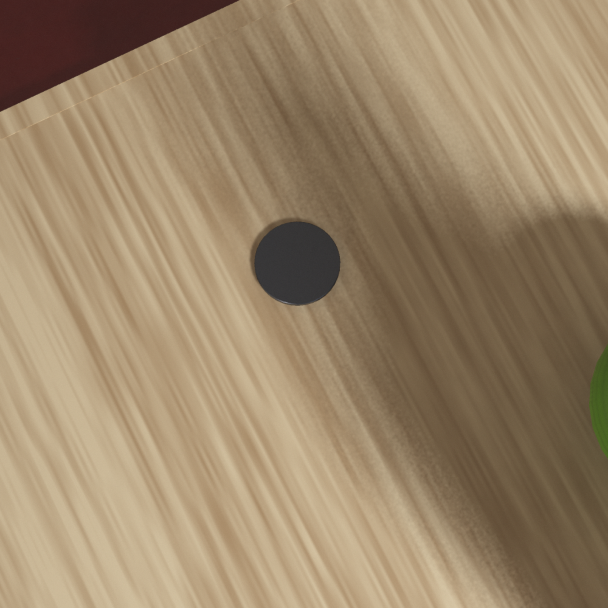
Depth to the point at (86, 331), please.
501 millimetres from the camera.
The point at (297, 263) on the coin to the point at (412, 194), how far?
Roughly 41 millimetres.
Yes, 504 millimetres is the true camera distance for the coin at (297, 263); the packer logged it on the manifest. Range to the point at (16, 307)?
503 millimetres from the camera.
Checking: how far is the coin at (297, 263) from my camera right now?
According to the information above, 504 millimetres.
